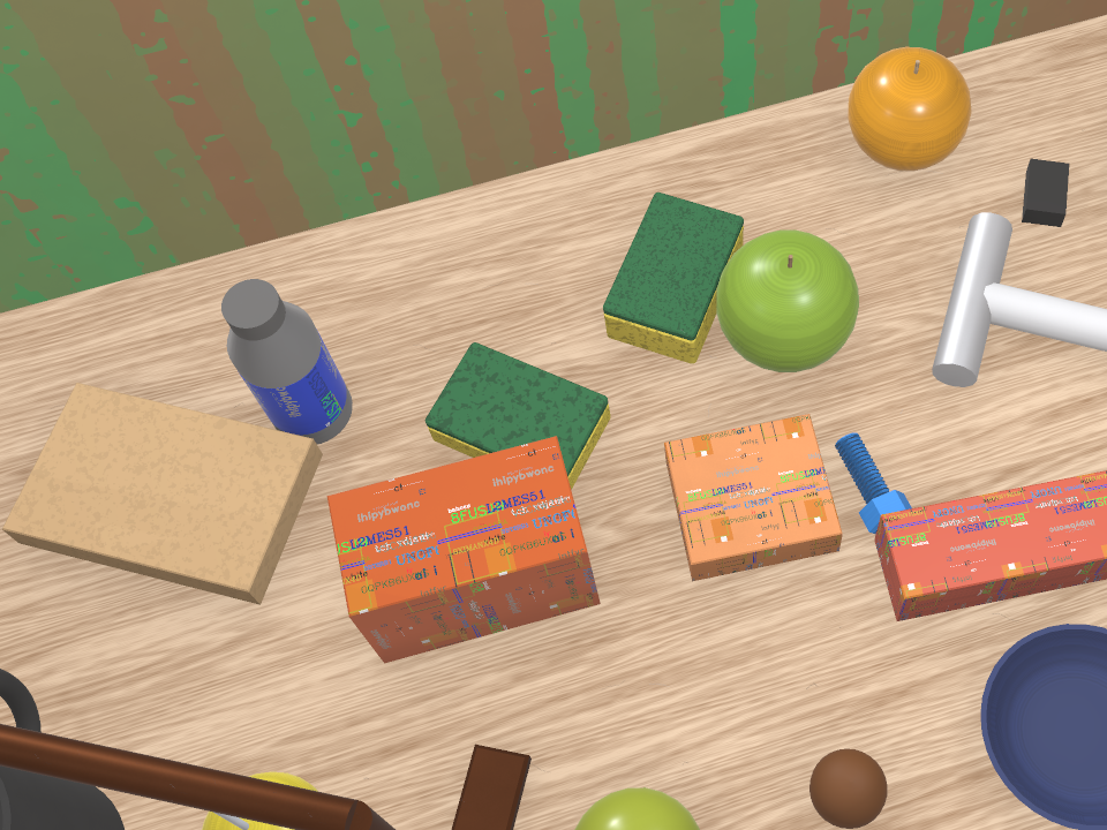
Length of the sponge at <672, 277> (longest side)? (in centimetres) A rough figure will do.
10
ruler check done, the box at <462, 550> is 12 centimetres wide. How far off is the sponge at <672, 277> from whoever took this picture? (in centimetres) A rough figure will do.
83
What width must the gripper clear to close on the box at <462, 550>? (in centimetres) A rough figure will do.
12
